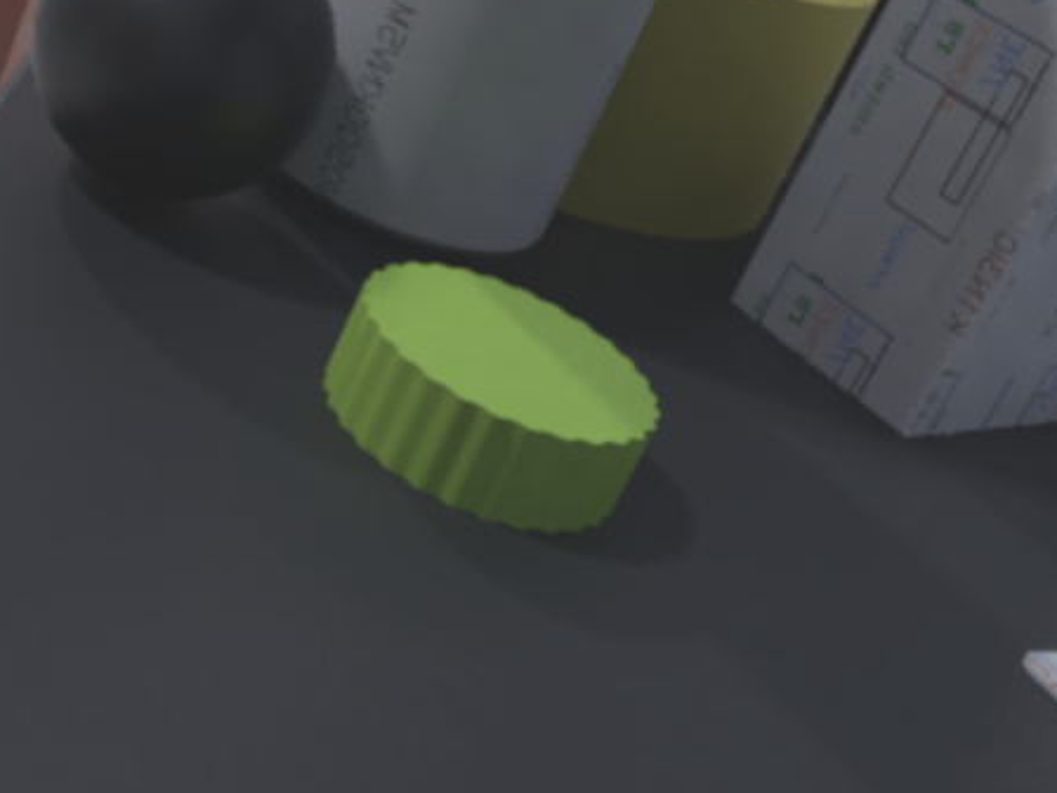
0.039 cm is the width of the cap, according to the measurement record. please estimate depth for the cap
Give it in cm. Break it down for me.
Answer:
0.039 cm can't be right, so I'll go by the picture.
Real span ≈ 3.9 cm
Edges: (344, 326), (631, 470)
Span in the image = √((631 − 344)² + (470 − 326)²) = 321 px
Focal length ≈ 1990 px
Distance from the camera = focal length × real span ÷ span in the image = 1990 × 3.9 ÷ 321 = 24.2 cm
